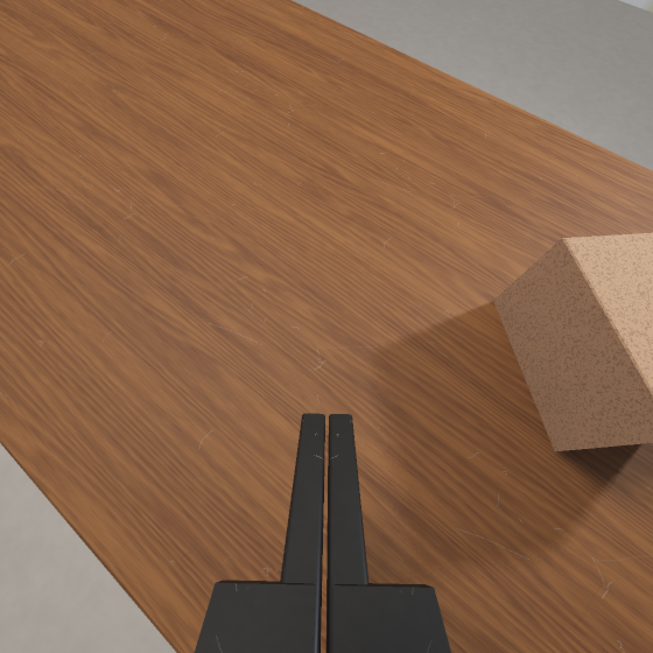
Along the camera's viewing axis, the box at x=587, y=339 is 16.7 centimetres out.
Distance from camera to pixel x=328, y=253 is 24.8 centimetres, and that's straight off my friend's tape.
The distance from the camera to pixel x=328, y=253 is 24.8 centimetres.
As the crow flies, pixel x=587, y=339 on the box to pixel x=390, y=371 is 10.8 centimetres.
